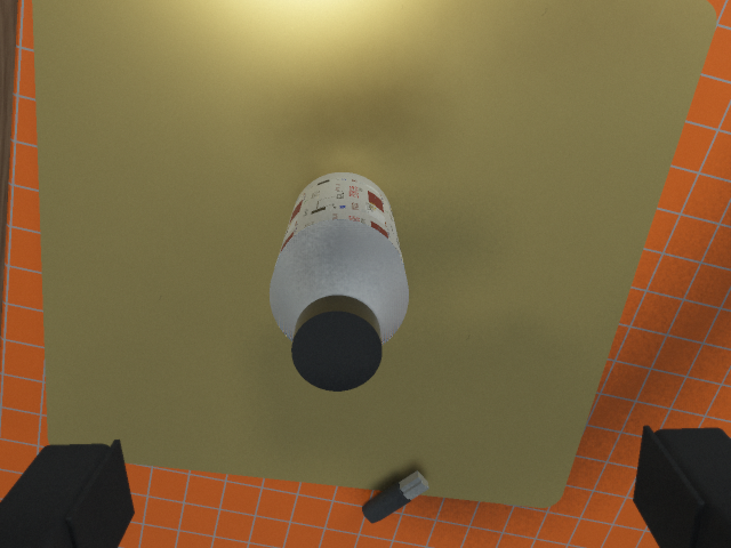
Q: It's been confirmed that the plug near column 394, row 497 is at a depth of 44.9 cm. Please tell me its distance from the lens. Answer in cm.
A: 44.9 cm
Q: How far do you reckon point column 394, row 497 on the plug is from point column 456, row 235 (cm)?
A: about 19.4 cm
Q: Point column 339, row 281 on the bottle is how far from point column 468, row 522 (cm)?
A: about 30.5 cm
